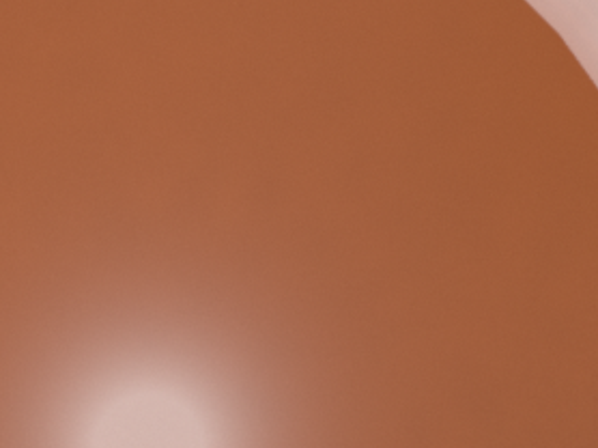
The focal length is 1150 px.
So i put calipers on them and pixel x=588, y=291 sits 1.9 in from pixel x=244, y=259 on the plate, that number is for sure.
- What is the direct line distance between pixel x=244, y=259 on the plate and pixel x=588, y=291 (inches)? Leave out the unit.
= 1.9
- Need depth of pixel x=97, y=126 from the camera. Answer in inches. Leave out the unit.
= 6.3
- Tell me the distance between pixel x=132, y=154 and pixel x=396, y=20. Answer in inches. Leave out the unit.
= 1.7
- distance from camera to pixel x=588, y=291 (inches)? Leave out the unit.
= 6.4
